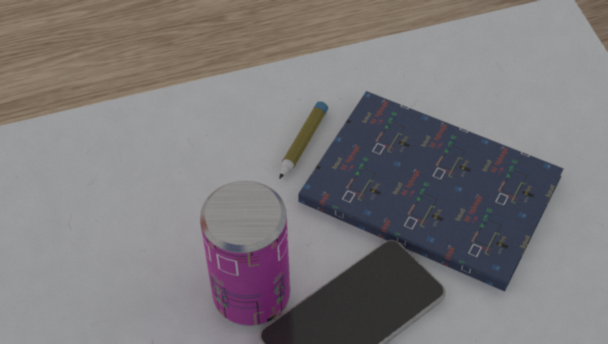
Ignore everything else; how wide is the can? 63 mm, roughly.
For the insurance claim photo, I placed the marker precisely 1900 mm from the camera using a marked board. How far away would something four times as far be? Going by the figure you gave, it's 7600 mm.
